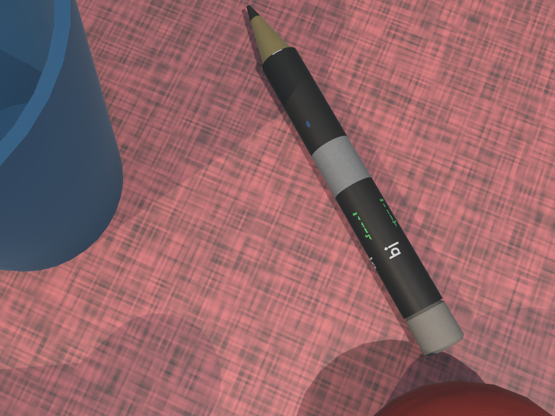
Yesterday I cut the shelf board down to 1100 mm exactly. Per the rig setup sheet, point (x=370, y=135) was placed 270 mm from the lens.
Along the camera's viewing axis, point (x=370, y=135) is 270 mm out.
